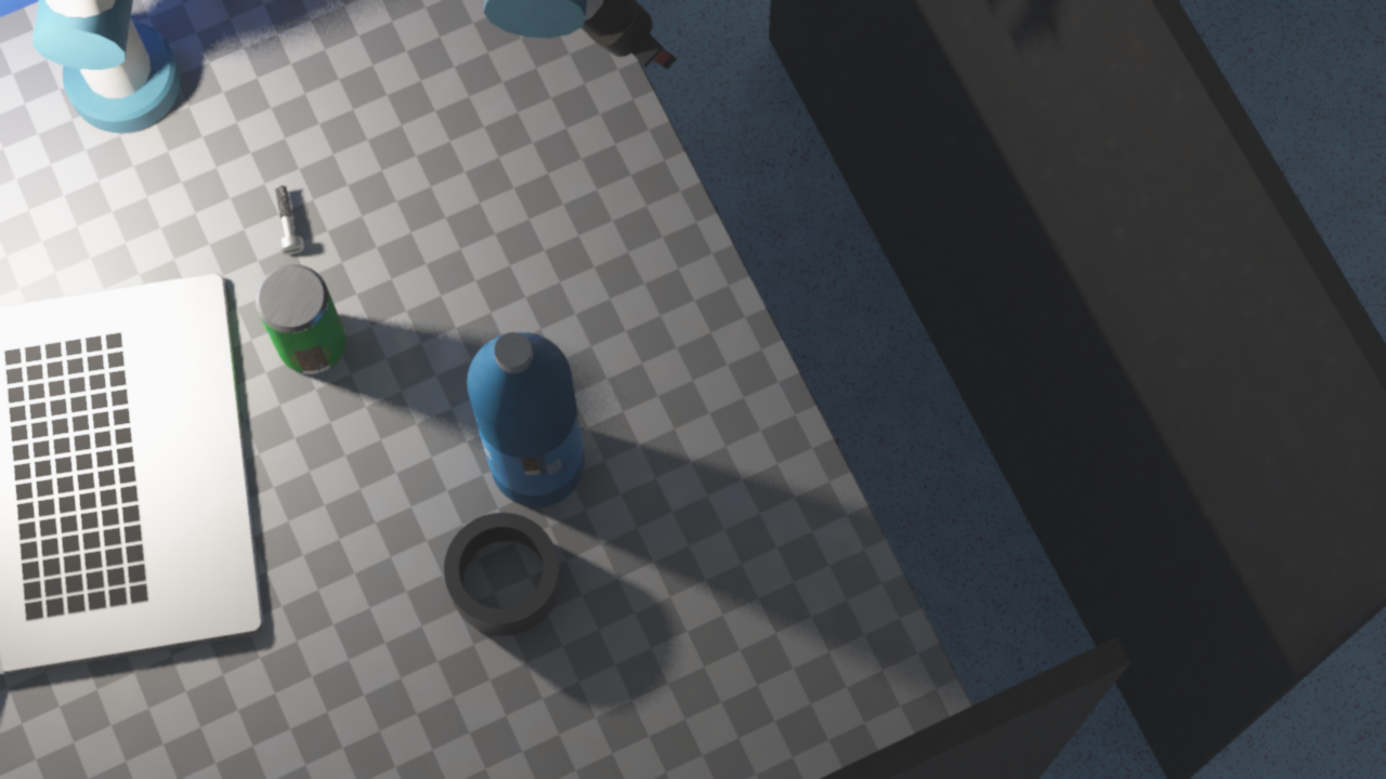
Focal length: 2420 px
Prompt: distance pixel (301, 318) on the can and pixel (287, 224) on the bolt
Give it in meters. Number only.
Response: 0.17

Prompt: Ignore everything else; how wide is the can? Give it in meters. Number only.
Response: 0.06

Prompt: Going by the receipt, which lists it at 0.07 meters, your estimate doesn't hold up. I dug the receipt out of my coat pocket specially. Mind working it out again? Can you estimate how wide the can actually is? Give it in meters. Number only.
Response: 0.07

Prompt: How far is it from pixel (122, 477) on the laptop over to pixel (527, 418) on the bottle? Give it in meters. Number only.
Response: 0.5

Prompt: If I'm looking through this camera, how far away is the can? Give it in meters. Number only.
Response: 2.37

